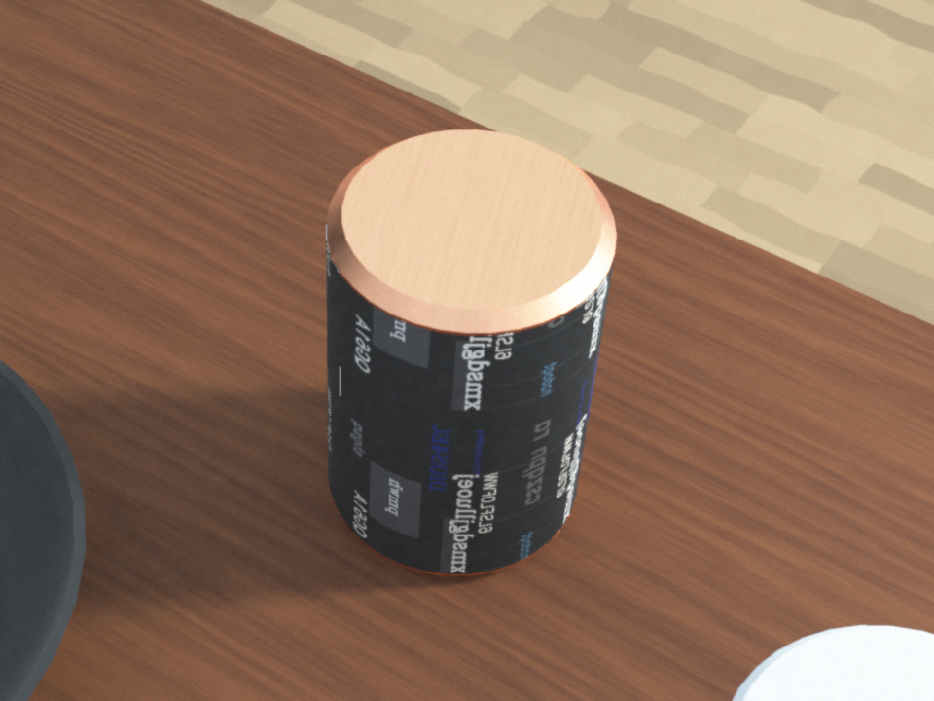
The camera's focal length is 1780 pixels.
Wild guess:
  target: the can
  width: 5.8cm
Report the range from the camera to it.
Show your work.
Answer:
True span ≈ 7.1 cm
Endpoints: (327, 352), (598, 352)
Apparent span = 598 - 327 = 271 px
Distance from the camera = focal length · true span / apparent span = 1780 · 7.1 / 271 = 46.6 cm
